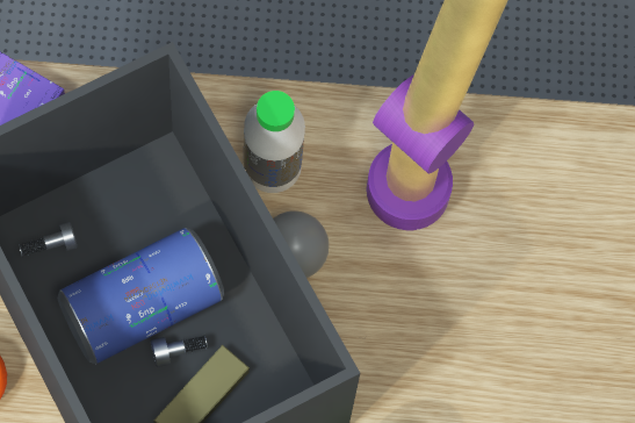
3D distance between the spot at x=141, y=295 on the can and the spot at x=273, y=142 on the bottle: 16 centimeters
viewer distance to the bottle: 181 centimeters
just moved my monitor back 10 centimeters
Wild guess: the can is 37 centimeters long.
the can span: 12 centimeters
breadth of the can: 6 centimeters
